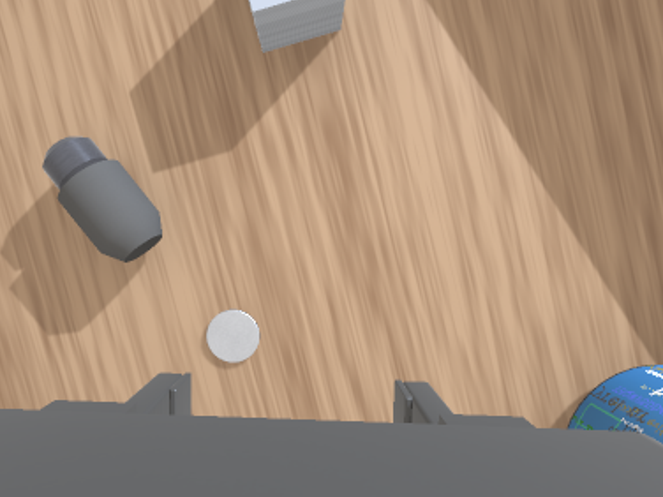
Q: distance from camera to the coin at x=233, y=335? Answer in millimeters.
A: 161
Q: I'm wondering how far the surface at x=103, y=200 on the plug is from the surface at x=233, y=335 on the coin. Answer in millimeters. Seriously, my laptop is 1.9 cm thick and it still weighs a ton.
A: 64
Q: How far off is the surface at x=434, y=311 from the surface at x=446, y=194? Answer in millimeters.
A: 42
